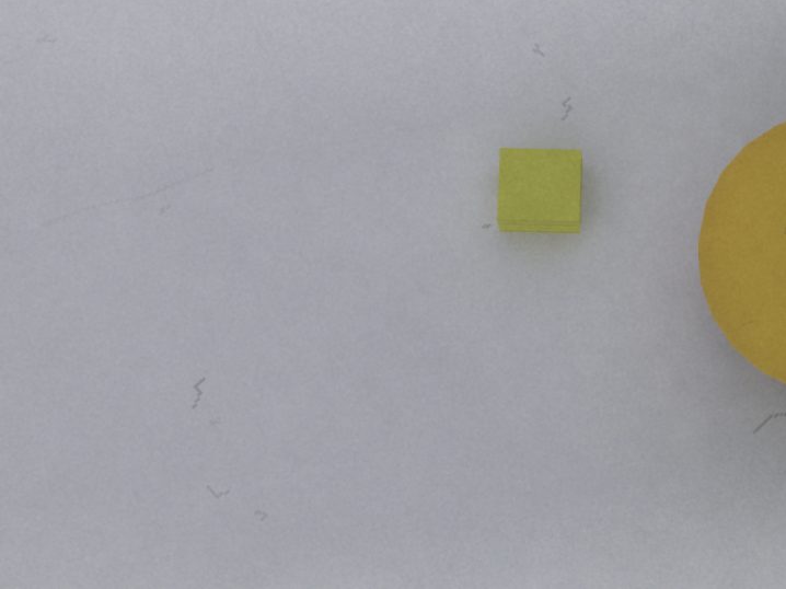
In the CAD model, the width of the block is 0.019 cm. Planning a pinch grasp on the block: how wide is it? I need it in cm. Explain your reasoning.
0.019 cm can't be right, so I'll go by the picture.
Depth ≈ 56.0 cm
Opposite edges: (499, 189), (581, 191)
Size in the image = √((581 − 499)² + (191 − 189)²) = 82 px
Focal length ≈ 2480 px
True size = depth × size in the image ÷ focal length = 56.0 × 82 ÷ 2480 = 1.9 cm
